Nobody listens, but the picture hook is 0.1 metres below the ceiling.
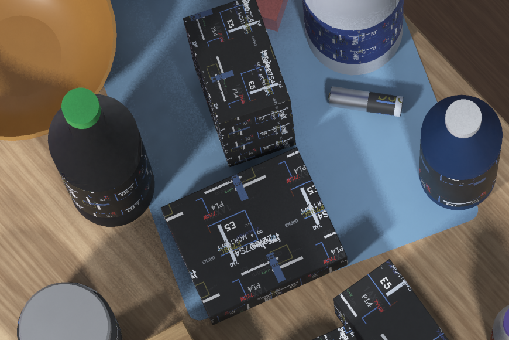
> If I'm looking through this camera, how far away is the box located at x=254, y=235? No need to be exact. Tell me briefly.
About 2.8 metres from the camera.
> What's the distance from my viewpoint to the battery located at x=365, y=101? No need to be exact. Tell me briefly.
2.8 metres from the camera.
